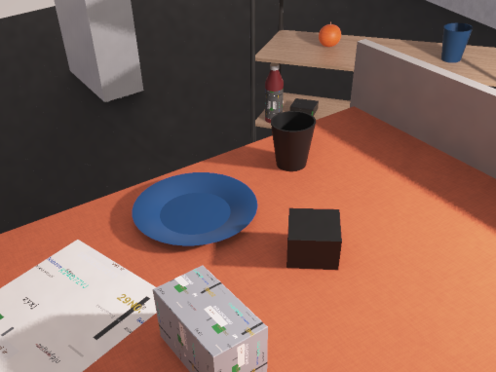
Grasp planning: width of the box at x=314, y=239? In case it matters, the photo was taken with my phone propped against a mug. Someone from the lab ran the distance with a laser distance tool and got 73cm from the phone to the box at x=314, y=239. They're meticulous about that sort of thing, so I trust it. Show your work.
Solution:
Distance from the camera = 73.0 cm (your figure)
Endpoints: (287, 237), (341, 239)
Apparent span = √((341 - 287)² + (239 - 237)²) = 54 px
Focal length ≈ 550 px
Actual span = distance from the camera · apparent span / focal length = 73.0 · 54 / 550 = 7.2 cm
